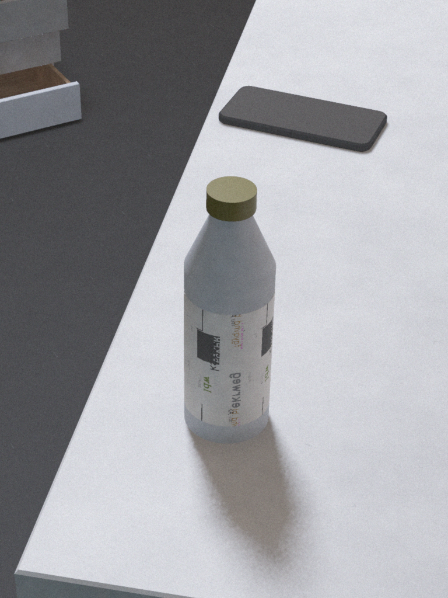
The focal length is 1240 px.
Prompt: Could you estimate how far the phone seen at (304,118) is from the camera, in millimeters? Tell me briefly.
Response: 1155 mm from the camera.

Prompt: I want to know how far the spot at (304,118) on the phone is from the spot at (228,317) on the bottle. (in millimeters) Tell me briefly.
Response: Straight line: 450 mm.

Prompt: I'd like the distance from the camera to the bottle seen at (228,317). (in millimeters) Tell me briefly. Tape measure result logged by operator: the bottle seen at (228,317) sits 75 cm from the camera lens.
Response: The depth is 750 mm.

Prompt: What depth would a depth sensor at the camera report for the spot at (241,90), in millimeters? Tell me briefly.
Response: 1200 mm from the camera.

